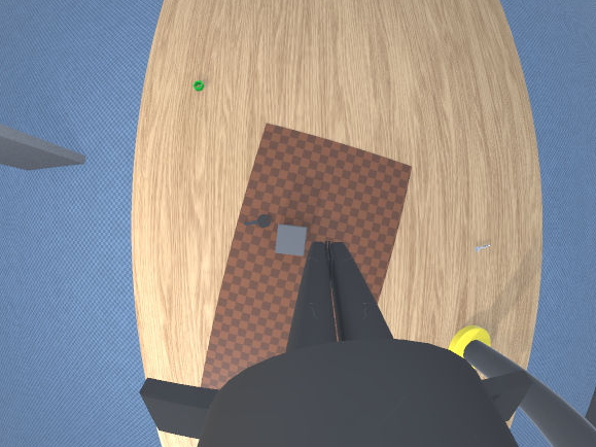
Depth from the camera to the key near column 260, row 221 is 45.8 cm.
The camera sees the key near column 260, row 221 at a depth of 45.8 cm.
